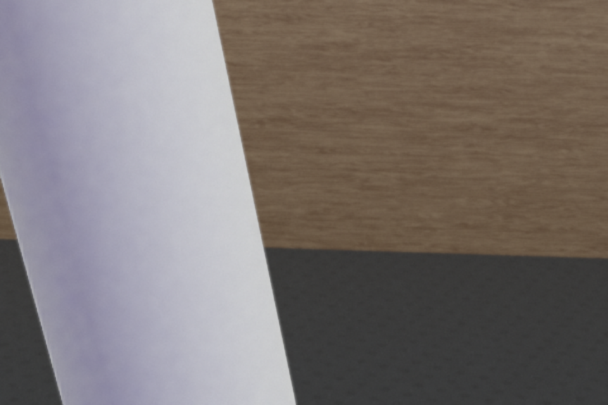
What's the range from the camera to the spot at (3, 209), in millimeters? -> 3663mm
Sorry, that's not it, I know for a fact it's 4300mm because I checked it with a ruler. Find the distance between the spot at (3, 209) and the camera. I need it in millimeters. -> 4300mm
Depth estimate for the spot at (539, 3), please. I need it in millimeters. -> 3983mm
